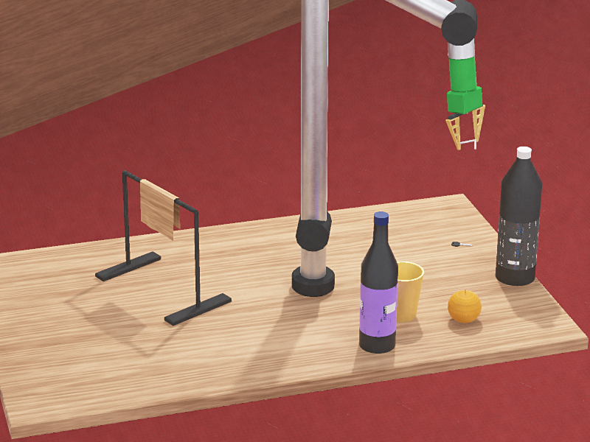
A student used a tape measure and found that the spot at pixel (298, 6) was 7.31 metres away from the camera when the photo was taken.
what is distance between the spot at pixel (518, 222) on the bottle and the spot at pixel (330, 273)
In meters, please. About 0.42 metres
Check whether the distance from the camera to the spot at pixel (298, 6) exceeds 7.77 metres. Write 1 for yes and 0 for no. 0
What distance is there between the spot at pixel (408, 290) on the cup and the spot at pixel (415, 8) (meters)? About 0.59 metres
